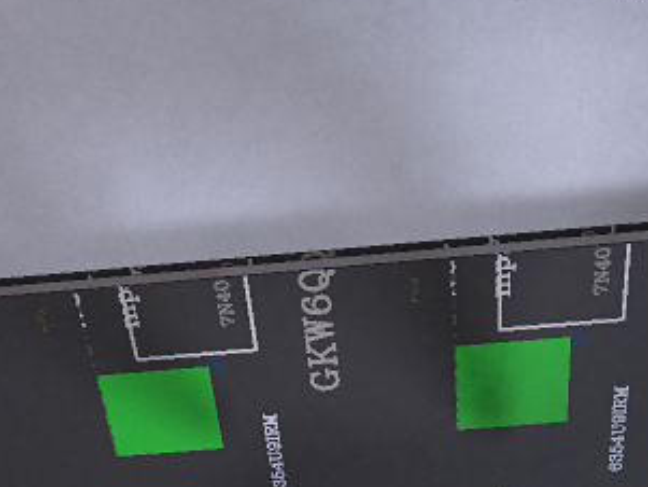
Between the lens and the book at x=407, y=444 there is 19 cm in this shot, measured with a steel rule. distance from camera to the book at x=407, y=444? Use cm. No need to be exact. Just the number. 19
